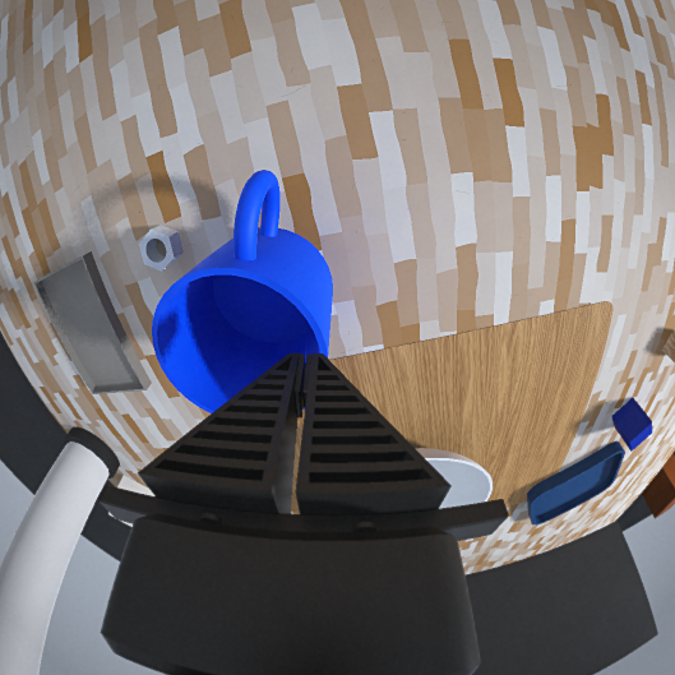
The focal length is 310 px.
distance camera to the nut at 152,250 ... 180 mm
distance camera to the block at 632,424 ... 239 mm
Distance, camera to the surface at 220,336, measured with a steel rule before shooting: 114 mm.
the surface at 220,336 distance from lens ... 114 mm
